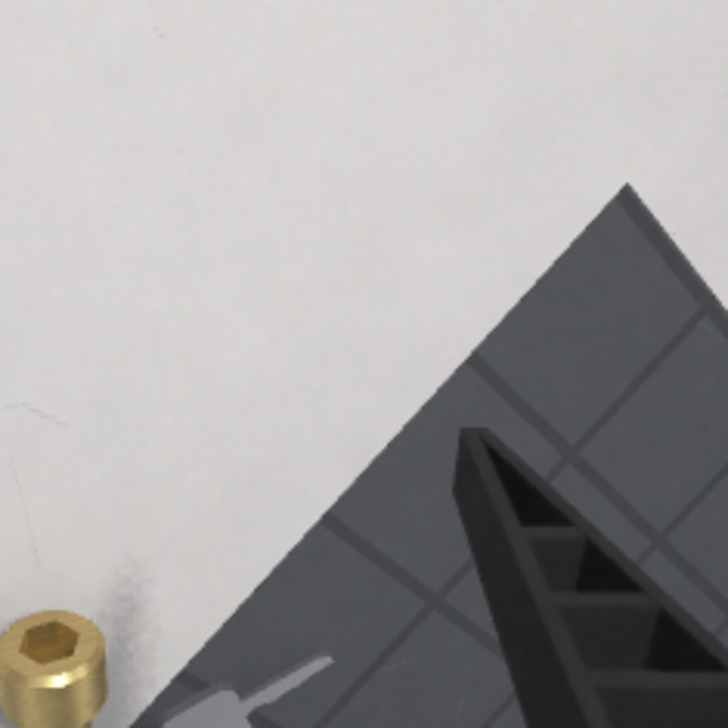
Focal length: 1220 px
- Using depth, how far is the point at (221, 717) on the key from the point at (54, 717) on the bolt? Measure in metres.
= 0.07
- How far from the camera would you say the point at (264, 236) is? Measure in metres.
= 0.27
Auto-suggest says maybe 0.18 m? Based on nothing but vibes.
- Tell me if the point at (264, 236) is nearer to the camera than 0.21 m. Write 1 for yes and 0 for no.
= 0
